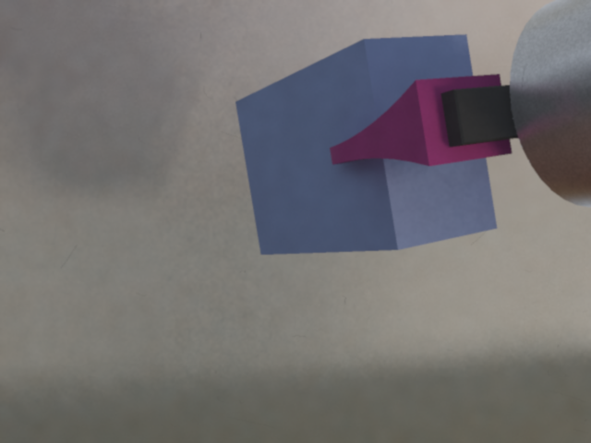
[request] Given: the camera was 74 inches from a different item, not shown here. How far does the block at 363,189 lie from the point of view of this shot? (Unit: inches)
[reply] 11 inches.
